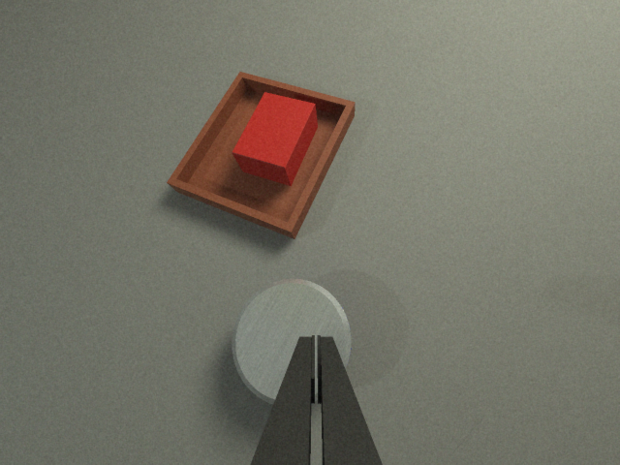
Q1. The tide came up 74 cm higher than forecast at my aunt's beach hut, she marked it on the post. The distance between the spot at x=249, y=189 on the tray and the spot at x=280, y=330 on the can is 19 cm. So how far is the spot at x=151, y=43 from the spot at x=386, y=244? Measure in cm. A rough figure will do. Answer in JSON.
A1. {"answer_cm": 53}

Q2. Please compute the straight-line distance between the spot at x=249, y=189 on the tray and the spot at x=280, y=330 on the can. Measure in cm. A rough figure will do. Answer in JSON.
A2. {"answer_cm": 19}

